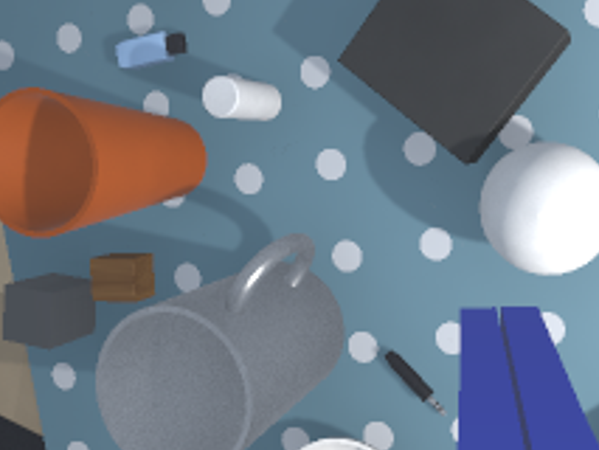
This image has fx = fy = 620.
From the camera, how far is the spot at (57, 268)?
It's 47.7 cm away.
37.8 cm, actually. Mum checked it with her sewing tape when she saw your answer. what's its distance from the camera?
Depth: 37.8 cm.
